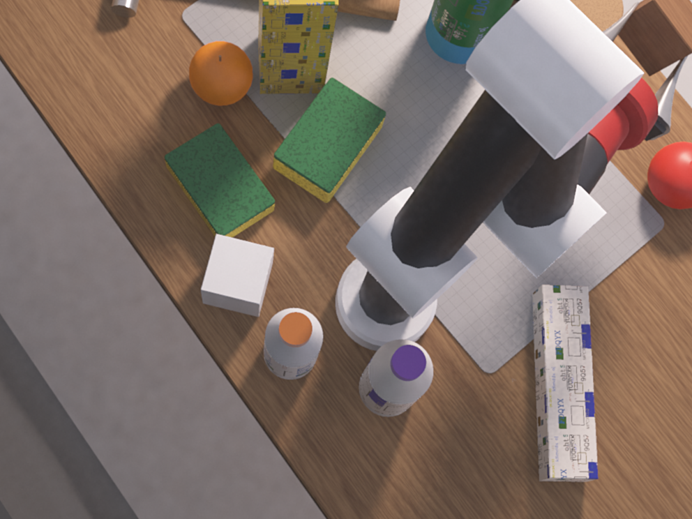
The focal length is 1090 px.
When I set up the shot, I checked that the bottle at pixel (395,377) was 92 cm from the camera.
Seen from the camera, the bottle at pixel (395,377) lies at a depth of 92 cm.
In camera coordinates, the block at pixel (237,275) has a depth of 100.5 cm.
